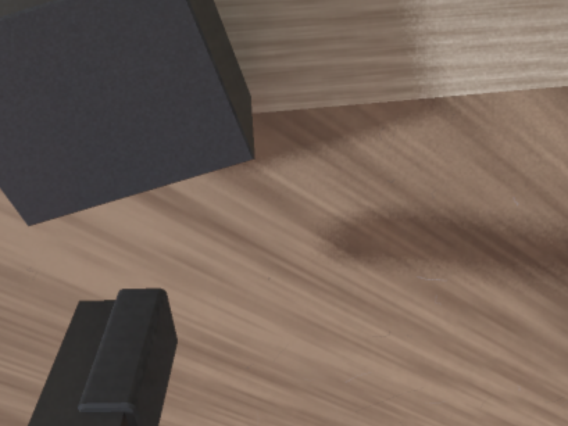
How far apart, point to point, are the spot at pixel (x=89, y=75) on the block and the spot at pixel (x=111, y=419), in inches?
2.1 inches
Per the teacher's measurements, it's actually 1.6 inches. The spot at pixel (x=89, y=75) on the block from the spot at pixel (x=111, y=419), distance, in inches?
1.6 inches
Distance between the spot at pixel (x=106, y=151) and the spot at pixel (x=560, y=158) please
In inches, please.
3.1 inches
